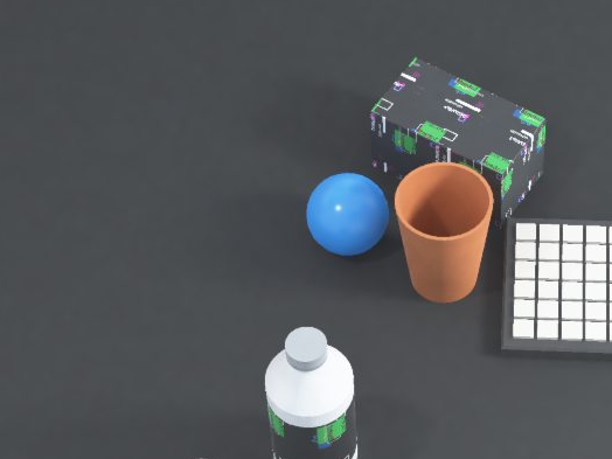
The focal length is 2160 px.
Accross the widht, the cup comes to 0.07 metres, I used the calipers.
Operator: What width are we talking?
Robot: Based on your figure, 0.07 metres.
